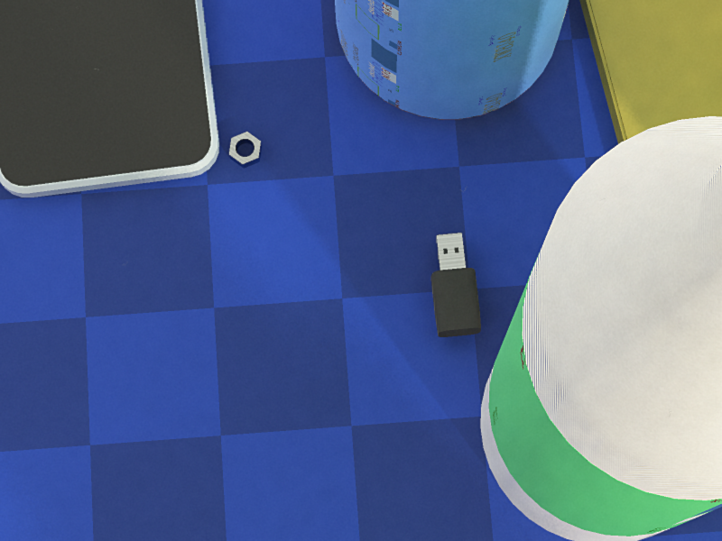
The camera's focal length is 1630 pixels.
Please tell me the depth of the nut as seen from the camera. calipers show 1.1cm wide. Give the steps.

Actual span = 1.1 cm (given)
Edges: (229, 156), (261, 143)
Span in pixels = √((261 − 229)² + (156 − 143)²) = 35 px
Depth = focal length × actual span / span in pixels = 1630 × 1.1 / 35 = 51.2 cm
